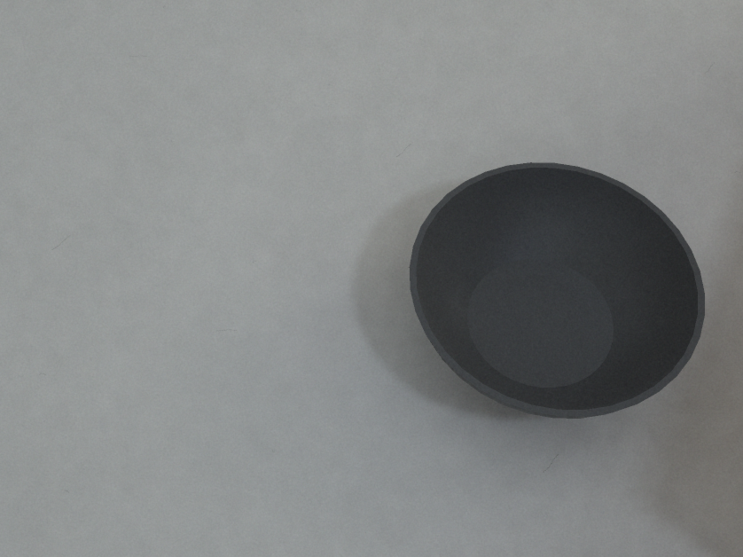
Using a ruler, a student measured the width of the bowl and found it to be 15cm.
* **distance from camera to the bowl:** 57cm
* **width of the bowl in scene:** 15cm
